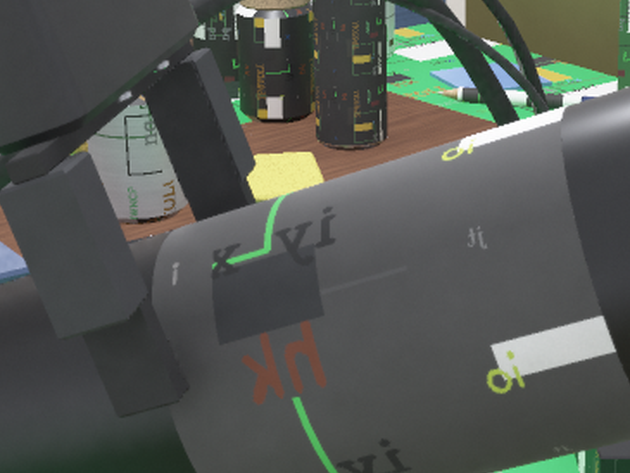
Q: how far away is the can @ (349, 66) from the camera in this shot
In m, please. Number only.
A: 1.242
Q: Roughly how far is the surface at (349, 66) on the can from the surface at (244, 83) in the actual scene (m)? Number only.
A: 0.122
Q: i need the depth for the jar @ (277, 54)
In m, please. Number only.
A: 1.312
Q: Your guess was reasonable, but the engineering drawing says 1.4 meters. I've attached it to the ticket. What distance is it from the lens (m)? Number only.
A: 1.4
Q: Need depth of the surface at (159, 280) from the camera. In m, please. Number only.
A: 0.494
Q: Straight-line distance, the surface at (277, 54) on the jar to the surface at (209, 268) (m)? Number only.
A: 0.925
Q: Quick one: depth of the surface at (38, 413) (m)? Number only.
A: 0.495
